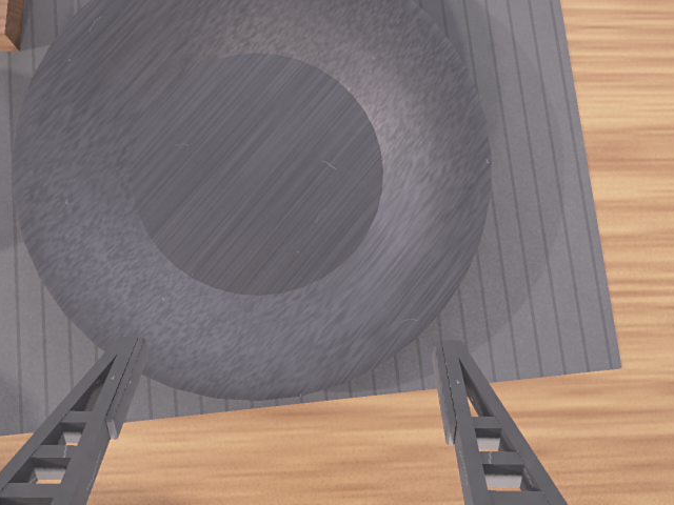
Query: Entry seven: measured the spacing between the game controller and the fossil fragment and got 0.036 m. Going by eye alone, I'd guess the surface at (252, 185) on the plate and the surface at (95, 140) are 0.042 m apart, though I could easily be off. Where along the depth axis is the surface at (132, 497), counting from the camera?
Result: 0.22 m
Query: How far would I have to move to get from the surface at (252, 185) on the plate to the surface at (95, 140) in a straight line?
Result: 0.054 m
